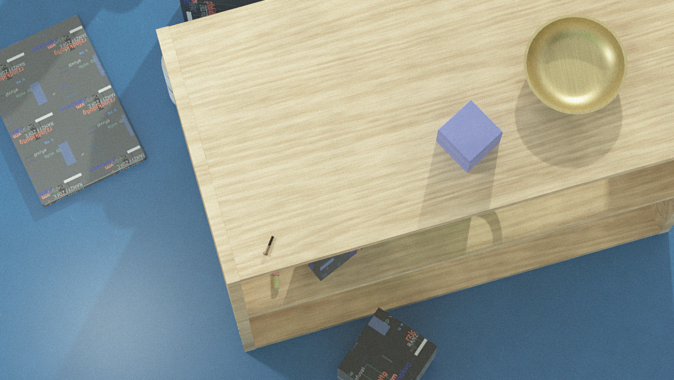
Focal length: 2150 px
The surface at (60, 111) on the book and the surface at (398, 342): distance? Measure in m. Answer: 0.5 meters
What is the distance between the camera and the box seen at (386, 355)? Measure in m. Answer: 2.43 meters
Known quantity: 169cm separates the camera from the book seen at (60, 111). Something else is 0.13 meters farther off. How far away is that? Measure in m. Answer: 1.82 meters
